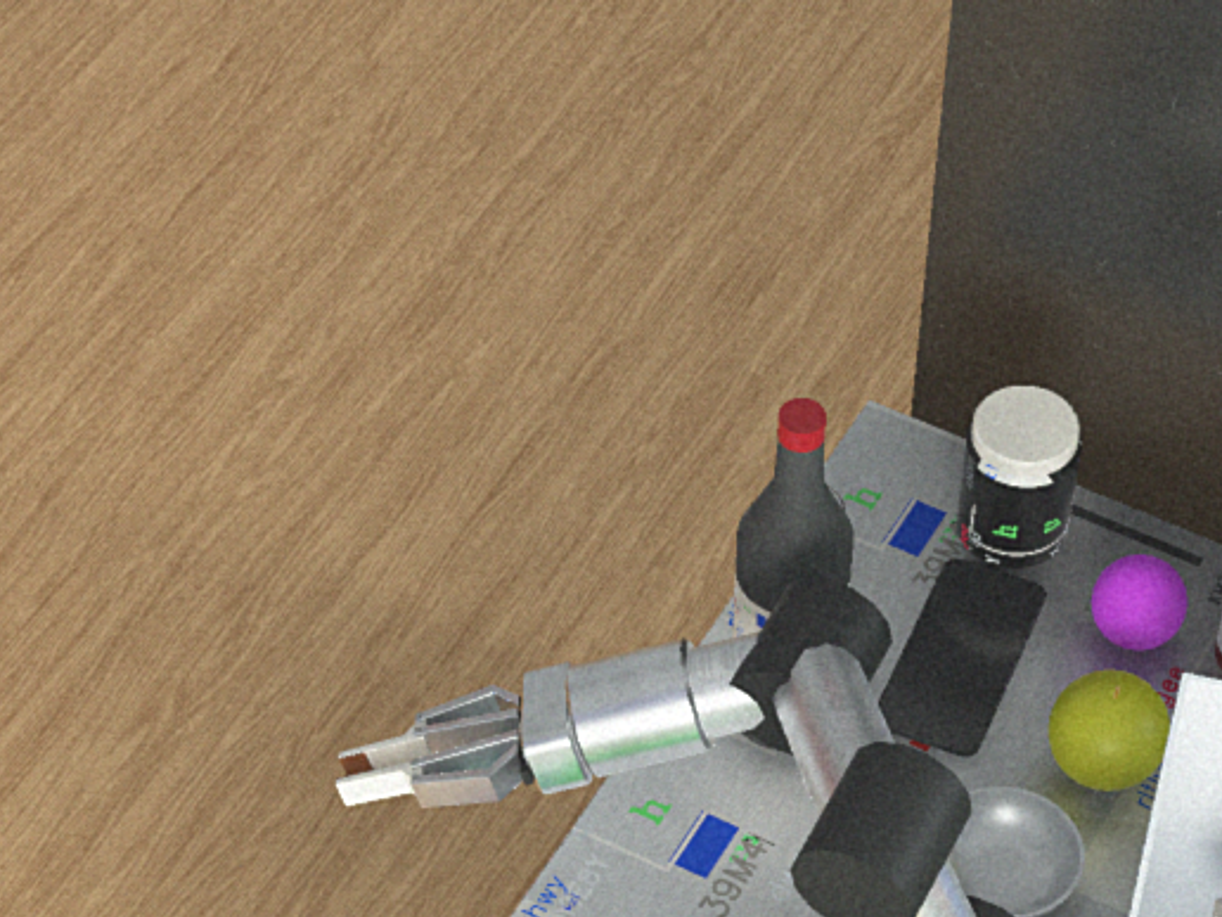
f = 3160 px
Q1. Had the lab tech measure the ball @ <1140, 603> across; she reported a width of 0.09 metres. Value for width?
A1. 0.09 metres

